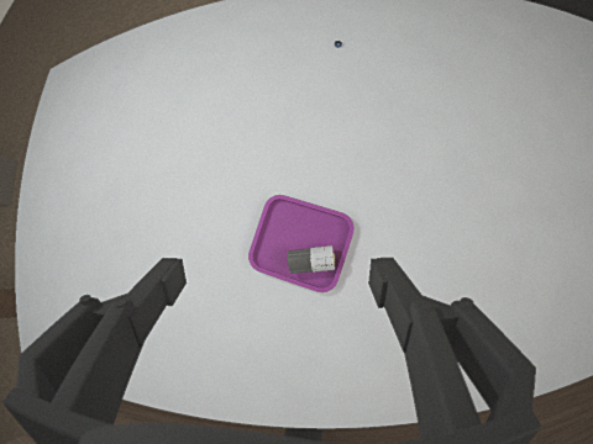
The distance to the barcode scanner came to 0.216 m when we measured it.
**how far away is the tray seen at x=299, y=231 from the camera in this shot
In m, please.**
Around 0.438 meters.

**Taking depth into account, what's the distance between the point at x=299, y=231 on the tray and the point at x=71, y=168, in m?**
Around 0.531 meters.

